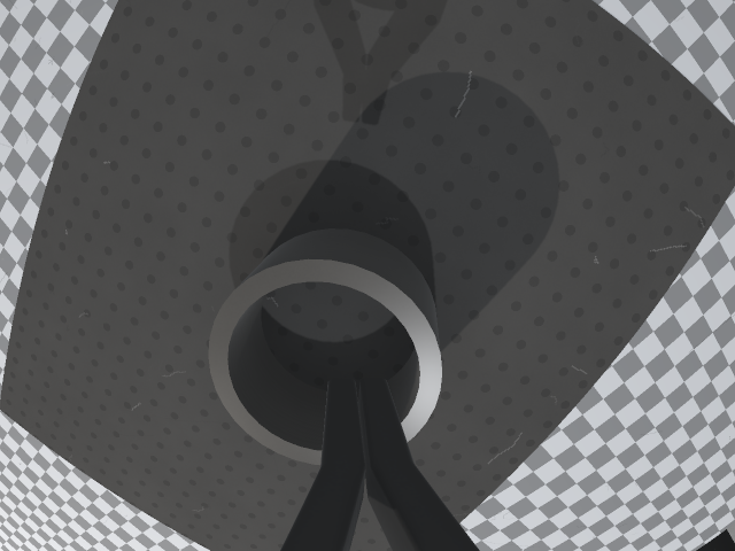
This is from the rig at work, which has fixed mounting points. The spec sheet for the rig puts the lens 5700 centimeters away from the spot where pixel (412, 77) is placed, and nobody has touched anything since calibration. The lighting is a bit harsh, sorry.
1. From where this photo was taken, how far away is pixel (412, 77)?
It looks closer to 19.5 centimeters, so I'd double-check that 5700 centimeters.
